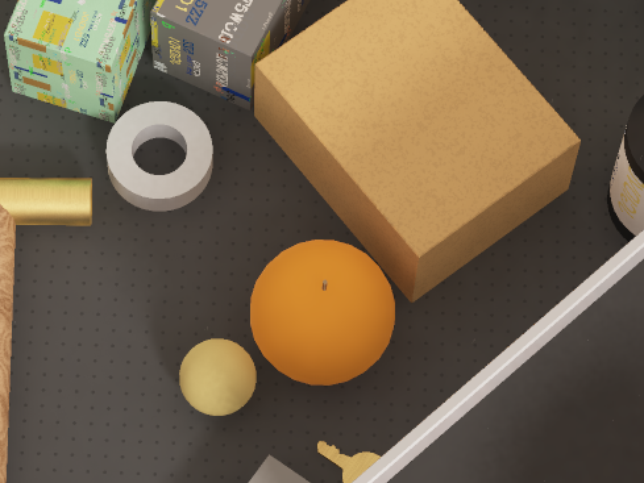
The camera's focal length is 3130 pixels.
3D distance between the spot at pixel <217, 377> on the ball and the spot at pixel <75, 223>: 13 centimetres
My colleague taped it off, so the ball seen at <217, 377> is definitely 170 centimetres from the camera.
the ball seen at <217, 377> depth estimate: 170 centimetres
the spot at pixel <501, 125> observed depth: 173 centimetres
